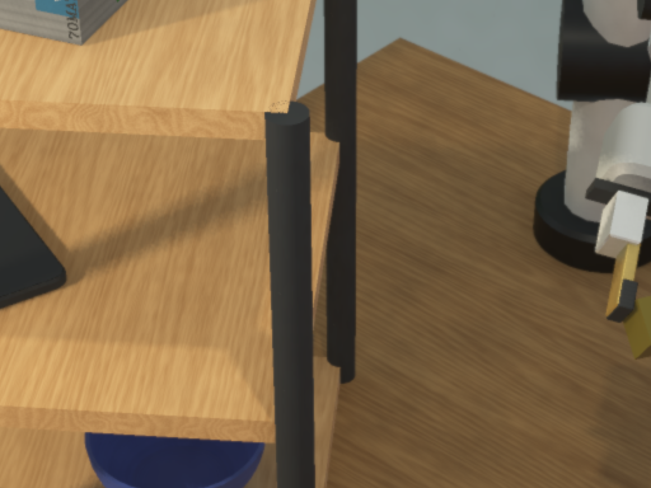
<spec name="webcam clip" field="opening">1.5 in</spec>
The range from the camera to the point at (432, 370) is 49.9 in.
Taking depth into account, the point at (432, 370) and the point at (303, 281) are 17.1 in apart.
